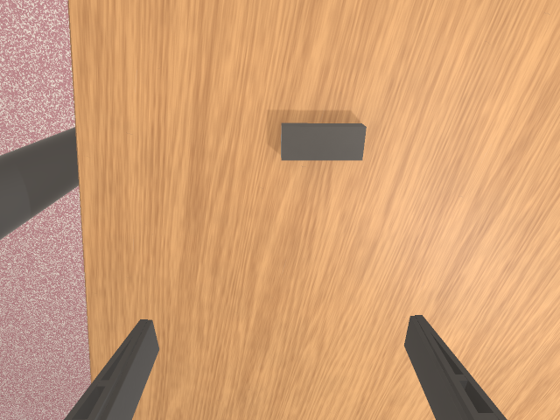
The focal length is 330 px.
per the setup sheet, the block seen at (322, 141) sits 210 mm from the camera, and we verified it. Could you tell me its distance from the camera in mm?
210 mm

